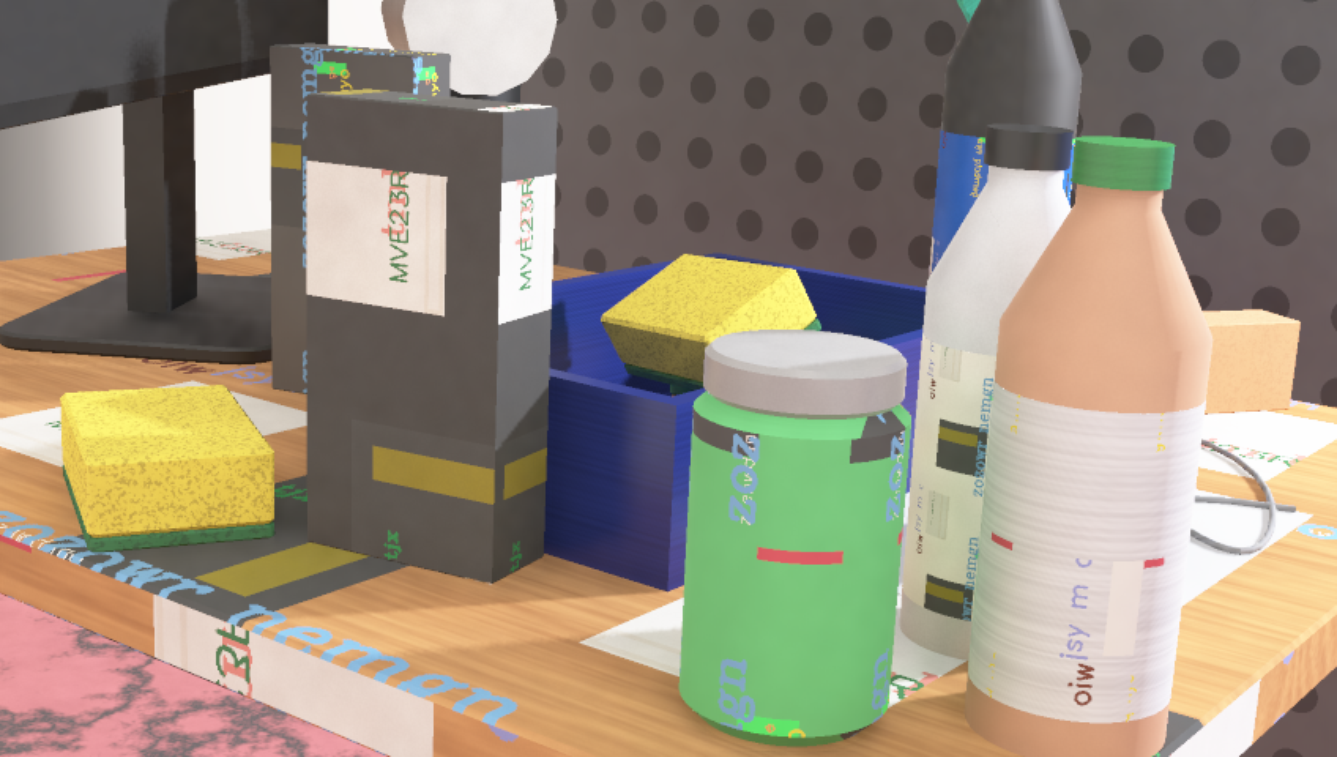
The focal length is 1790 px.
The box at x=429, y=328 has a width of 10 cm.
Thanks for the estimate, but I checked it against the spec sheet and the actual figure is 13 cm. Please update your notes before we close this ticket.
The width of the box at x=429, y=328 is 13 cm.
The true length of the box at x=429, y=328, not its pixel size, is 25 cm.
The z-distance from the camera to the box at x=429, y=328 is 92 cm.
